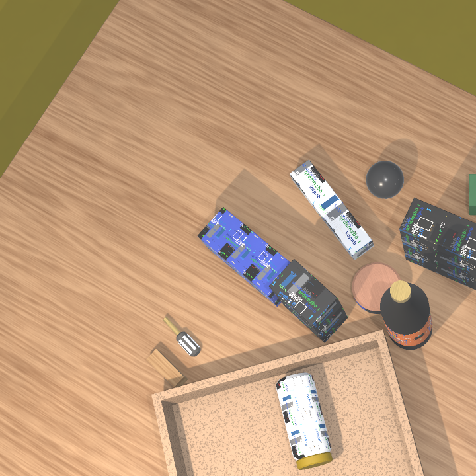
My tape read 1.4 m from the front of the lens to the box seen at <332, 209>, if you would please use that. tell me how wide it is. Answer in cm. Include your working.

Distance = 140.0 cm (as stated)
Edges: (321, 217), (342, 201)
Size in the image = √((342 − 321)² + (217 − 201)²) = 26 px
Focal length ≈ 1100 px
Actual size = distance × size in the image ÷ focal length = 140.0 × 26 ÷ 1100 = 3.3 cm
